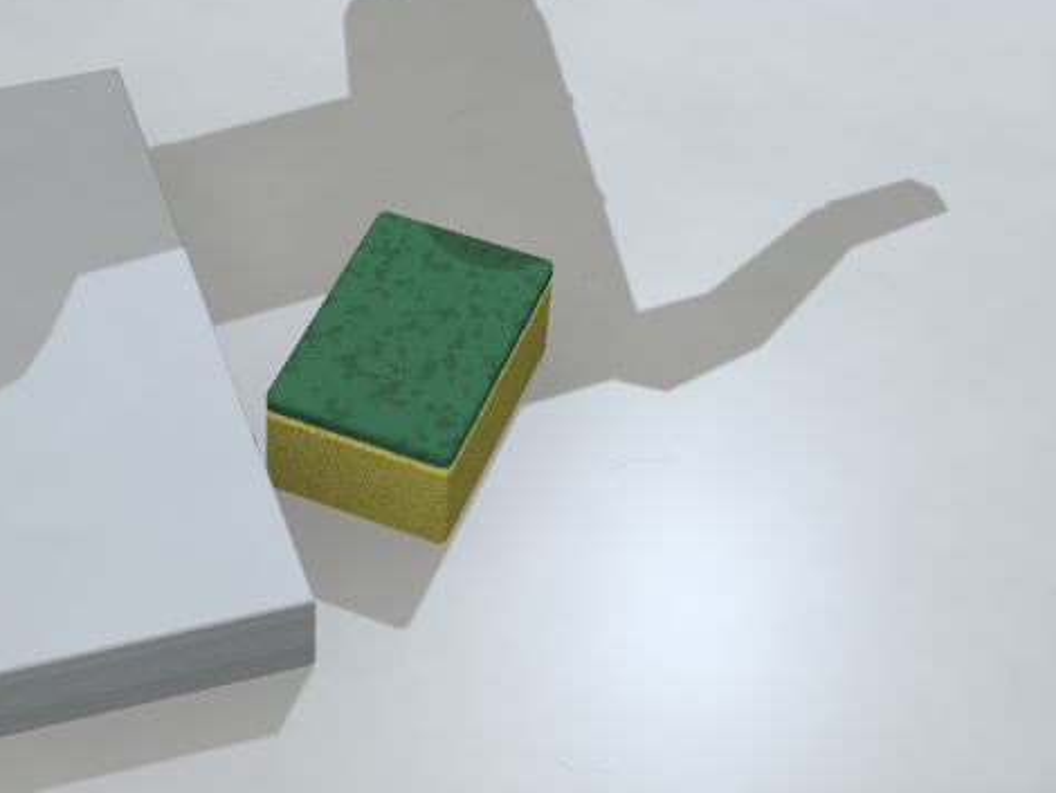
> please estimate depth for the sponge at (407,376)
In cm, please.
roughly 73.8 centimetres
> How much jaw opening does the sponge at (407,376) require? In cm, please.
roughly 6.7 centimetres
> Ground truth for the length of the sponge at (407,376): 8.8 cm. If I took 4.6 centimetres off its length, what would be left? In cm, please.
4.2 centimetres
